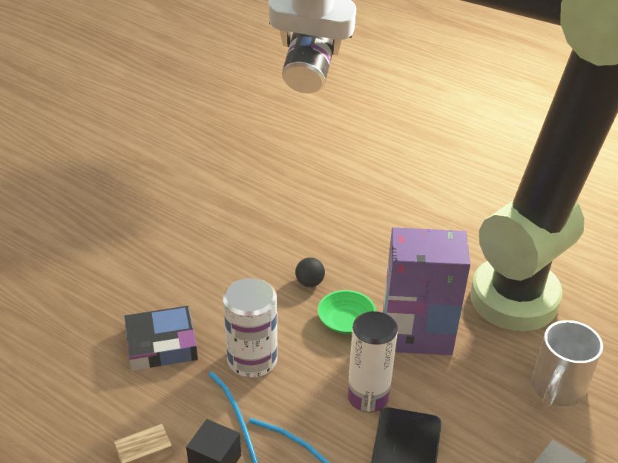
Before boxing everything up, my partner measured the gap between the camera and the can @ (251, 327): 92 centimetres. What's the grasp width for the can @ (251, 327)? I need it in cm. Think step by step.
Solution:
Depth ≈ 92.0 cm (given)
Edges: (225, 328), (276, 327)
Size in the image = √((276 − 225)² + (328 − 327)²) = 51 px
Focal length ≈ 860 px
Real size = depth × size in the image / focal length = 92.0 × 51 / 860 = 5.5 cm
